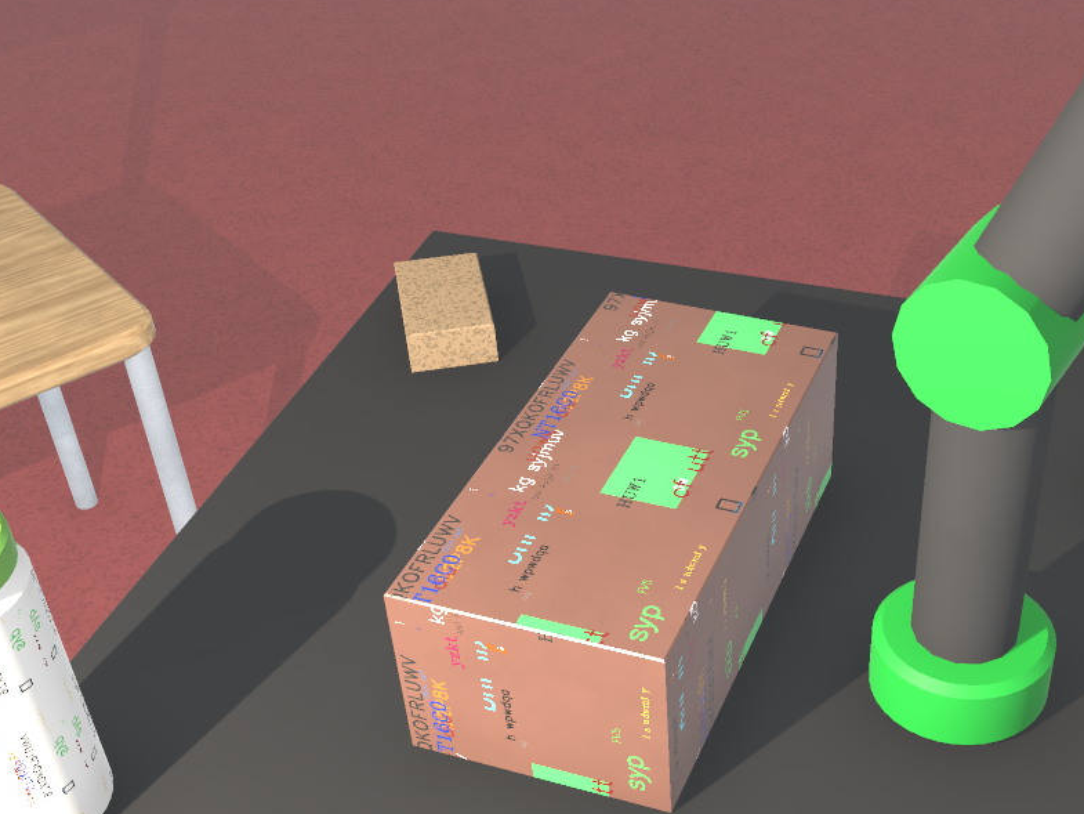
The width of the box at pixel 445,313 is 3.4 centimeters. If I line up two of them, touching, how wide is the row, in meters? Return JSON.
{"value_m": 0.068}
